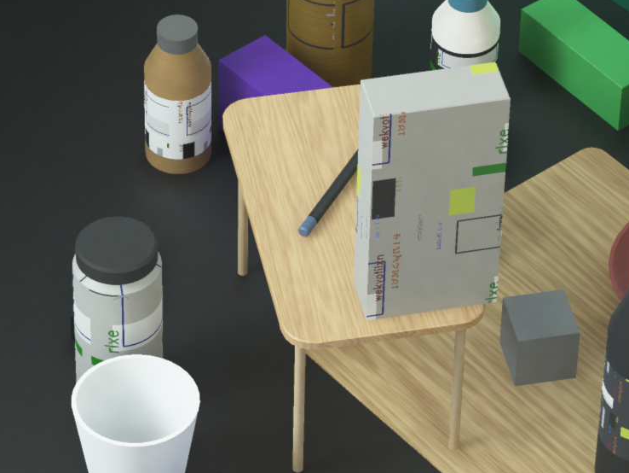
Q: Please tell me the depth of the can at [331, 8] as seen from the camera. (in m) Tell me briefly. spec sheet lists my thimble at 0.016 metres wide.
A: Roughly 2.89 m from the viewpoint.
